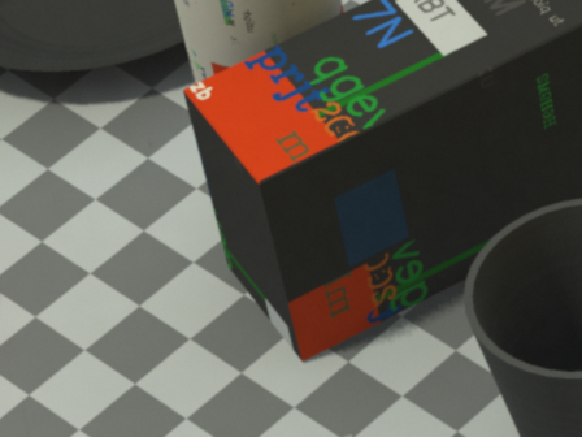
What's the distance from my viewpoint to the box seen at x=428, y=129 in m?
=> Somewhere near 1.39 m.
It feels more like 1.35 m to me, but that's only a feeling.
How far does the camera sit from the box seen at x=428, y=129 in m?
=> Roughly 1.39 m from the viewpoint.
